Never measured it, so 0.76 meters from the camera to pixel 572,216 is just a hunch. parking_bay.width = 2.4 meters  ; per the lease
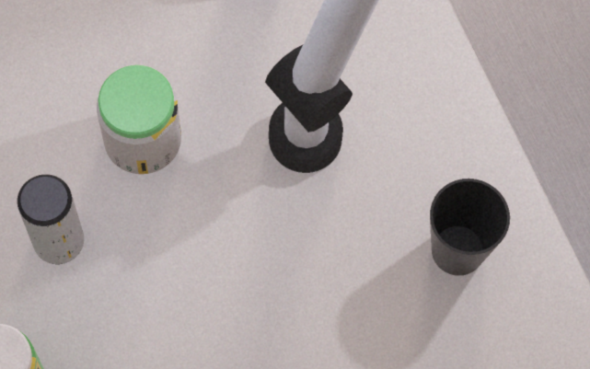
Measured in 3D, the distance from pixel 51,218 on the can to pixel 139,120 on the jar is 0.14 meters.
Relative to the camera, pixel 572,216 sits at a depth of 2.8 meters.
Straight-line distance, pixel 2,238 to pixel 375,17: 0.47 meters.
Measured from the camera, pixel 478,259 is 1.74 meters away.
